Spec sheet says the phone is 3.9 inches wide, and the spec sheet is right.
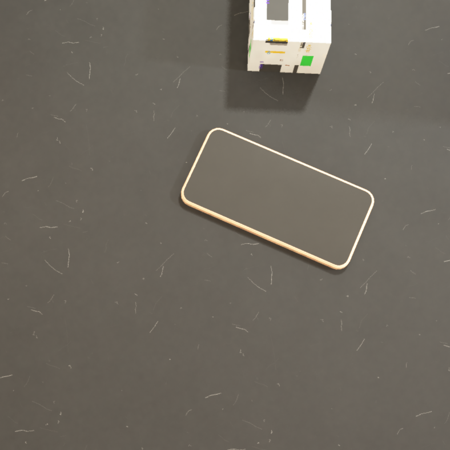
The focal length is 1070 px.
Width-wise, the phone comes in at 3.9 inches.
